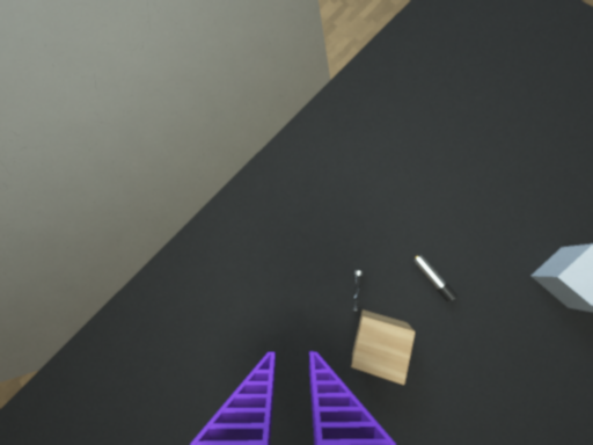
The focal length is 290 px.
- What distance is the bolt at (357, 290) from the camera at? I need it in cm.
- 27.1cm
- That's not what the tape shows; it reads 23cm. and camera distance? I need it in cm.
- 23cm
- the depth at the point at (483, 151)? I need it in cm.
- 23.1cm
